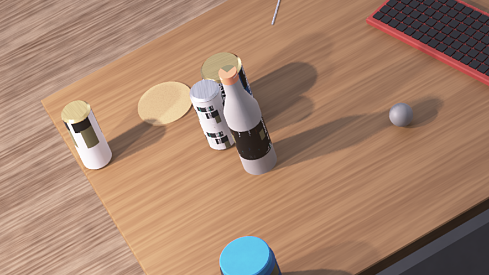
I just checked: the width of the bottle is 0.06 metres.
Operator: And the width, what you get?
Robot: 0.06 metres wide.
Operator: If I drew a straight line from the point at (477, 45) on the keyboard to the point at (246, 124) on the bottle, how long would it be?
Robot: It comes to 0.46 metres.
